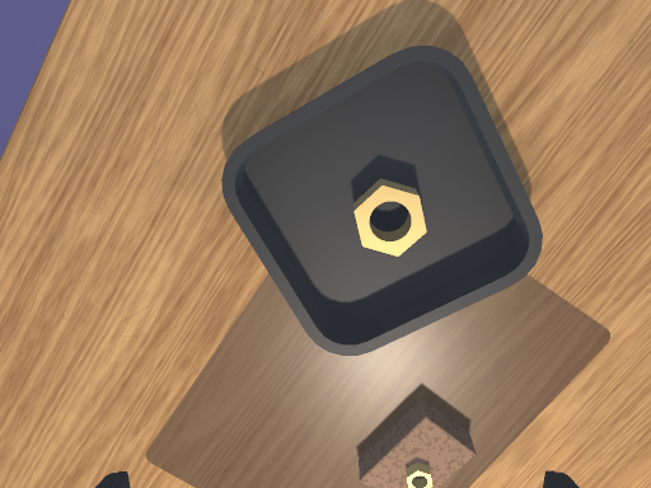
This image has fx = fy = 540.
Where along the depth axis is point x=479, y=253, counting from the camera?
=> 33.9 centimetres
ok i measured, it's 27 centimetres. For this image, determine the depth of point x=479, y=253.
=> 27 centimetres
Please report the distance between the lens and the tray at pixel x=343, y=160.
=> 25.9 centimetres
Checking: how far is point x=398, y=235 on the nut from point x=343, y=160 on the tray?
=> 4.4 centimetres
